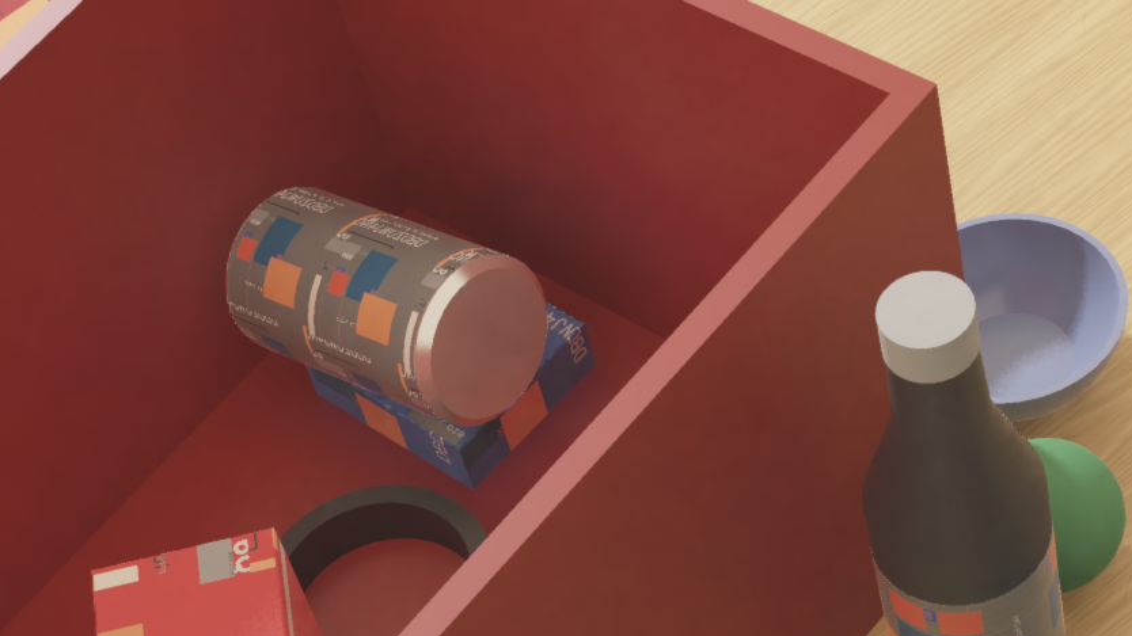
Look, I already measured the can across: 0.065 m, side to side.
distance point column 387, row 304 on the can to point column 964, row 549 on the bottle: 0.268 m
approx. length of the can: 0.133 m
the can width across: 0.065 m
